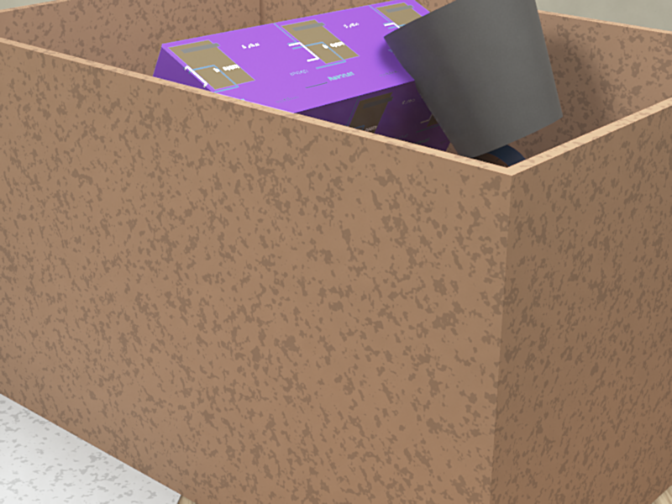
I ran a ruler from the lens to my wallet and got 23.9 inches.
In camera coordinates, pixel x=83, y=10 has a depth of 28.8 inches.
